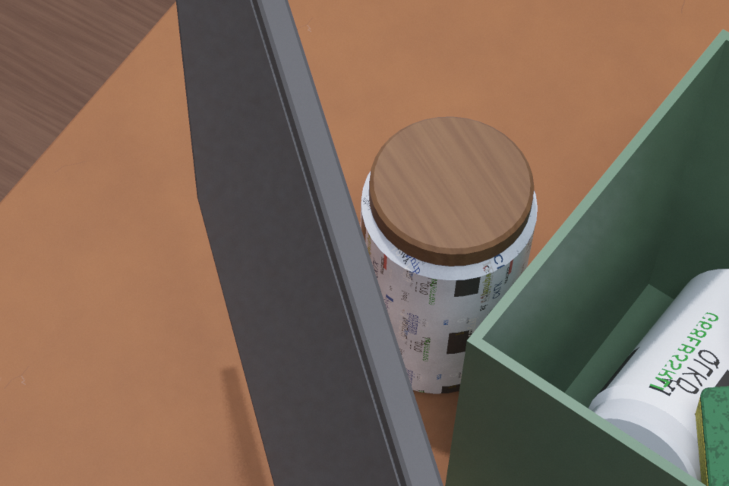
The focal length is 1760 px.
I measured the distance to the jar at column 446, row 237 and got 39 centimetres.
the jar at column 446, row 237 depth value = 39 centimetres
